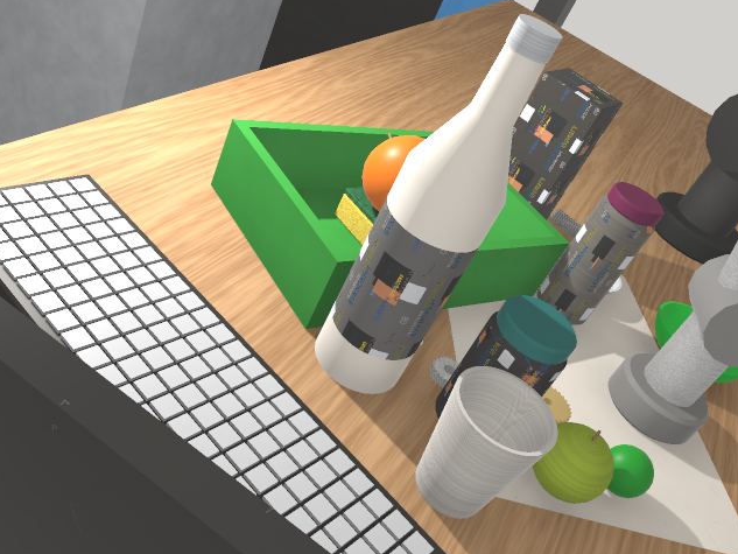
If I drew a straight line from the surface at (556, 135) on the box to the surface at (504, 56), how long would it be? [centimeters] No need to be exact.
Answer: 36cm
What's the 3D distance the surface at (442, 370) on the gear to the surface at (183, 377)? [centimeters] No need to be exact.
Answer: 23cm
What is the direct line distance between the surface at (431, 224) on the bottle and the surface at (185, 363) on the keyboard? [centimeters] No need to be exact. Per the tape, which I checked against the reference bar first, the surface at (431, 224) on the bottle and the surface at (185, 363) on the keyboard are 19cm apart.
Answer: 19cm
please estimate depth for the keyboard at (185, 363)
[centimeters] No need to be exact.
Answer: 51cm
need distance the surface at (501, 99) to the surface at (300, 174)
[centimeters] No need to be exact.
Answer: 33cm
